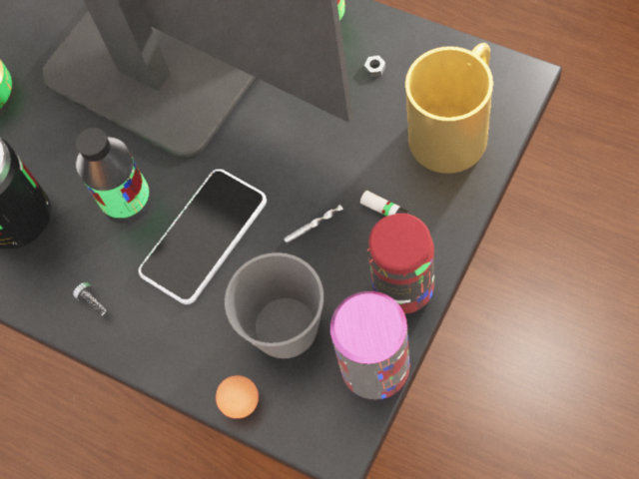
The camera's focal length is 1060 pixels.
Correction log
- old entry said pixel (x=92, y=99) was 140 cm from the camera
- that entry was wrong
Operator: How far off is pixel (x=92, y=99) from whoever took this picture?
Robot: 116.5 cm.
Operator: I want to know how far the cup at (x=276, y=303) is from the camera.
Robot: 105.1 cm.
